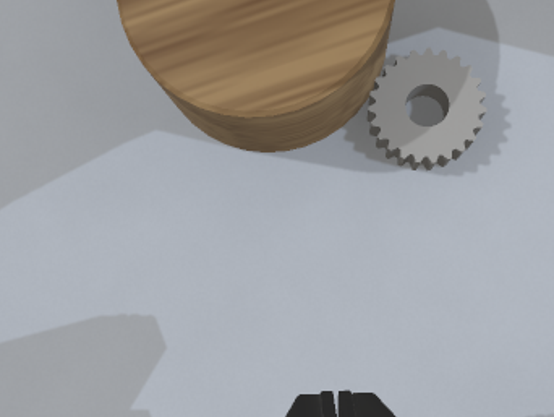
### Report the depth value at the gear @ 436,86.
Looks like 0.161 m.

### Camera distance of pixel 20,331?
I'd say 0.17 m.

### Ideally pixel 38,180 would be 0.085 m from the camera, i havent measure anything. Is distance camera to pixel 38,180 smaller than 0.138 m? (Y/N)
N

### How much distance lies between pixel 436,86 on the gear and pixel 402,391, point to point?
0.069 m

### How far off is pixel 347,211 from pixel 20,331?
I'd say 0.084 m.

